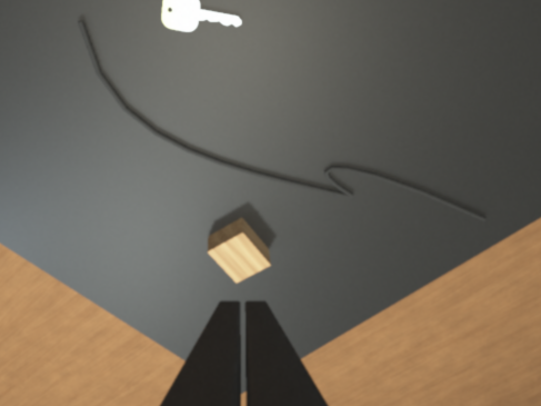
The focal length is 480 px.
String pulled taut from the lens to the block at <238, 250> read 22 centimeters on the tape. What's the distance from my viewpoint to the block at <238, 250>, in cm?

22

